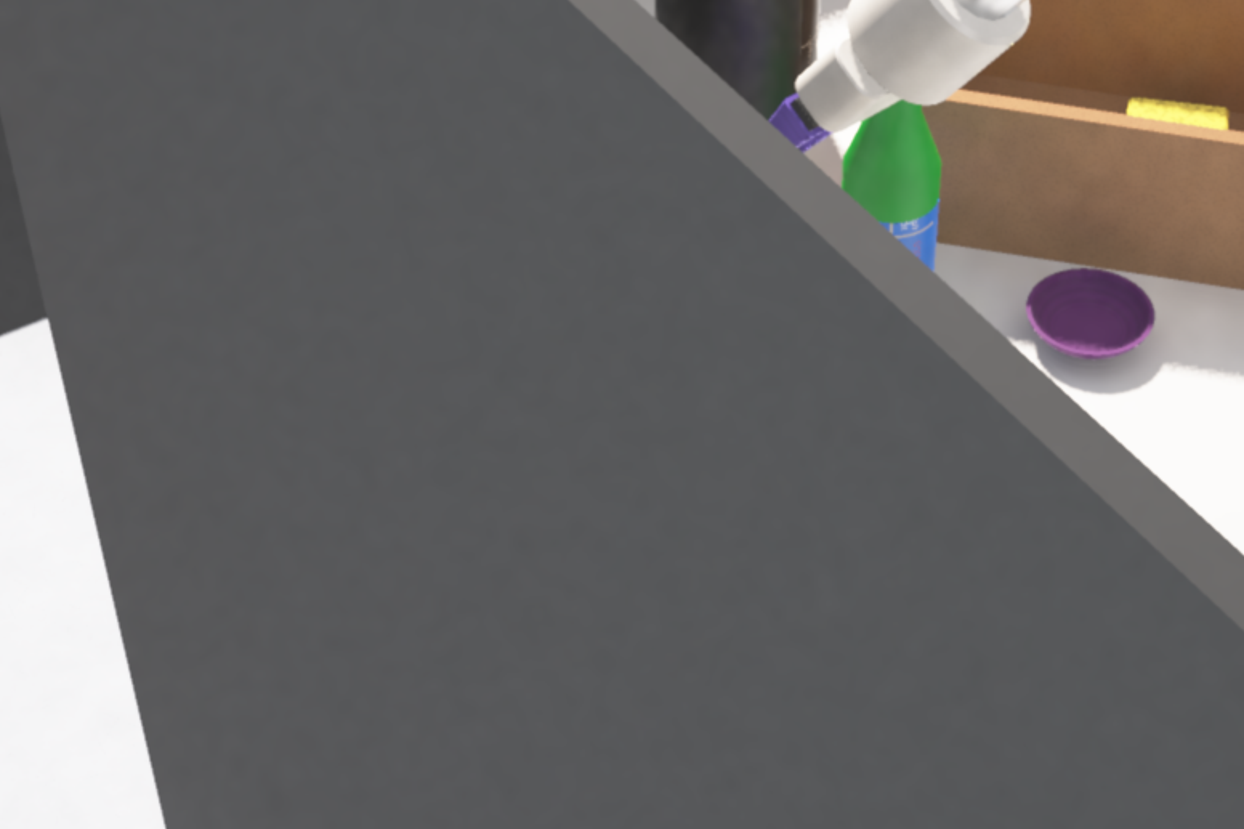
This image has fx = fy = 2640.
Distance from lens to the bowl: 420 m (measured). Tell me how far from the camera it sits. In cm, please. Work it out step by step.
420 m can't be right, so I'll go by the picture.
Actual size ≈ 8.1 cm
Endpoints: (1028, 313), (1153, 313)
Size in pixels = 1153 - 1028 = 125 px
Depth = focal length · actual size / size in pixels = 2640 · 8.1 / 125 = 171.1 cm
